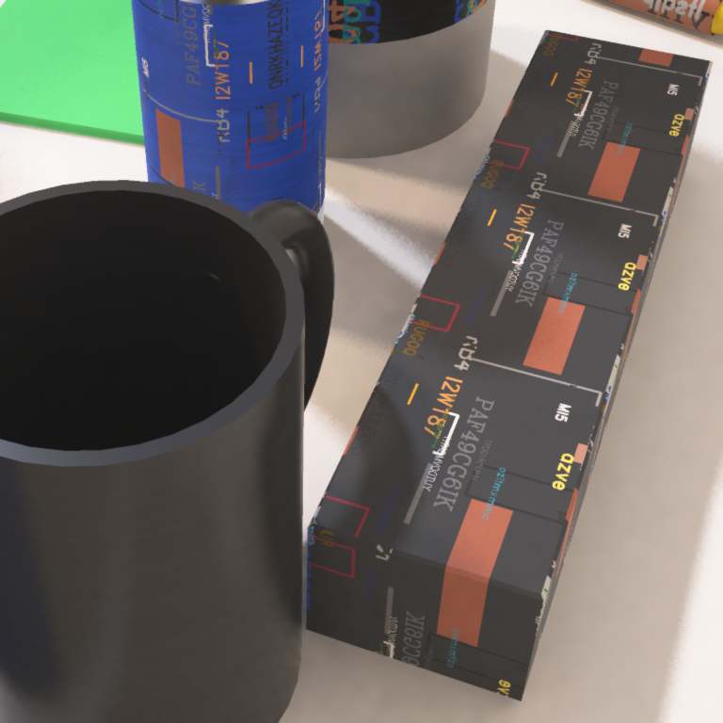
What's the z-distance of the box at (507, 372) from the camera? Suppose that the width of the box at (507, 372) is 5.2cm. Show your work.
Physical span ≈ 5.2 cm, as given
Opposite edges: (409, 317), (619, 381)
Span in the image = √((619 − 409)² + (381 − 317)²) = 220 px
Focal length ≈ 1380 px
Distance = focal length × physical span ÷ span in the image = 1380 × 5.2 ÷ 220 = 32.6 cm
